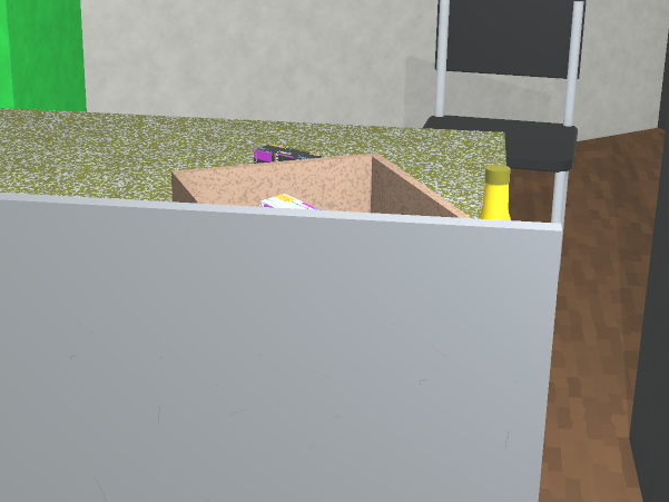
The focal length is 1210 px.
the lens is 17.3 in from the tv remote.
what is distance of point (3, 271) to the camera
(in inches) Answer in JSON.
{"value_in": 43.3}
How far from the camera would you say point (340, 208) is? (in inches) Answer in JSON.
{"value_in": 67.7}
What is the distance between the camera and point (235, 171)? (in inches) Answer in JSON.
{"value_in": 64.8}
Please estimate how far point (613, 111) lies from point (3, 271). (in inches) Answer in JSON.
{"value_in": 172.8}
